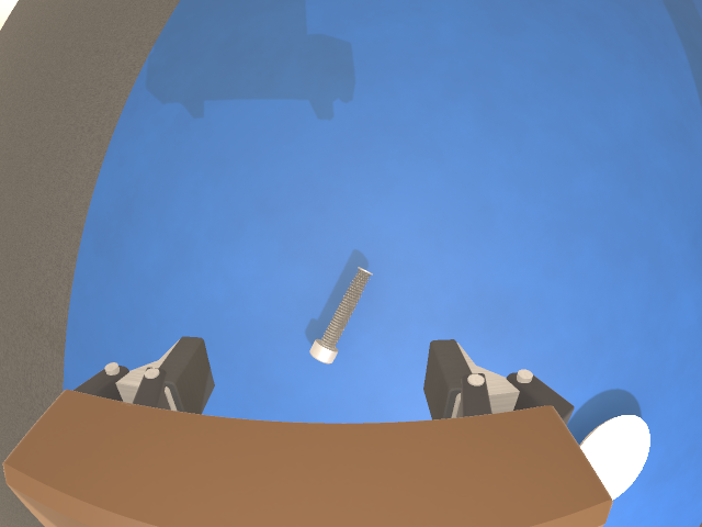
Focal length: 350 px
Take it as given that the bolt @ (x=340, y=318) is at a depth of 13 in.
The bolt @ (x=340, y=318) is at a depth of 13 in.
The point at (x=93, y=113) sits 72.5 in from the camera.
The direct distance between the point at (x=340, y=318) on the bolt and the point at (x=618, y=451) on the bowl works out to 15.3 in.
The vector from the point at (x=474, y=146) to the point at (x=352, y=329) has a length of 9.2 in.
